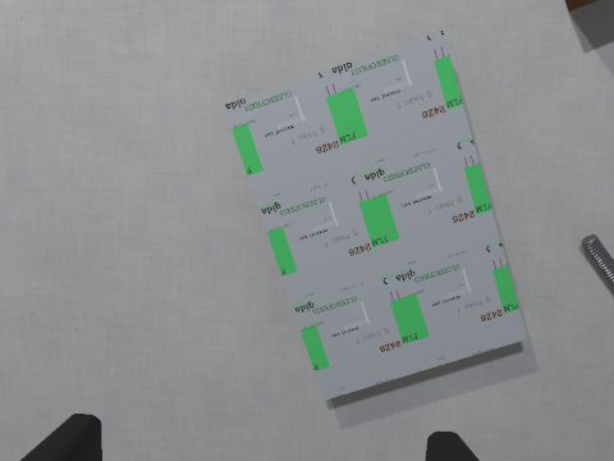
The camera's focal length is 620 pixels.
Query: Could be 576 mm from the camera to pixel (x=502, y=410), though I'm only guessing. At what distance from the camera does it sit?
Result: about 418 mm
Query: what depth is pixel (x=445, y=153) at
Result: about 365 mm
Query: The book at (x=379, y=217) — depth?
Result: about 372 mm
